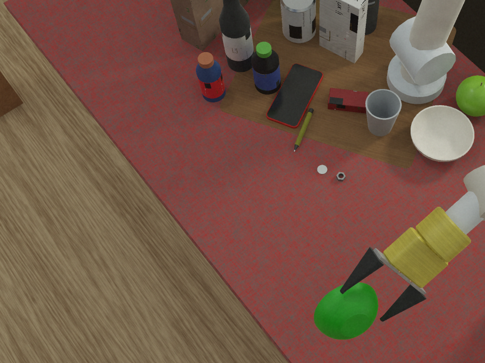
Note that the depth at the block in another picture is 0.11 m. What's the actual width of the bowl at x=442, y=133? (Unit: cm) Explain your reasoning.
Depth ≈ 134.5 cm
Opposite edges: (410, 133), (474, 133)
Size in the image = 474 - 410 = 64 px
Focal length ≈ 670 px
True size = depth * size in the image / focal length = 134.5 * 64 / 670 = 12.8 cm
